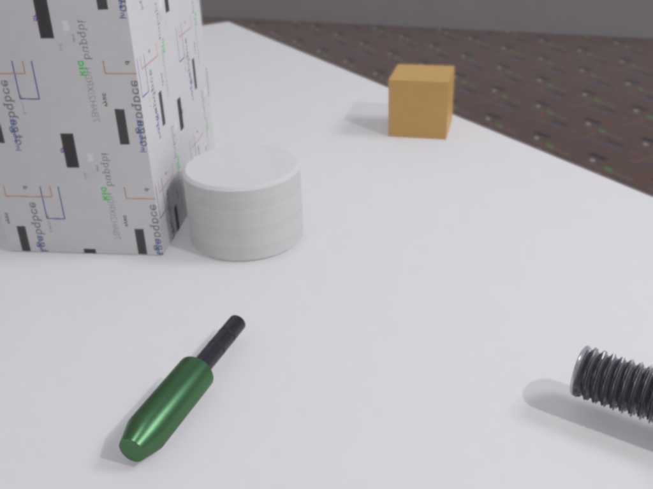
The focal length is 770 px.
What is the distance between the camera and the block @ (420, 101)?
42 centimeters.
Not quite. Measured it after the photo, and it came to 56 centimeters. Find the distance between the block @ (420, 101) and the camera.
56 centimeters.
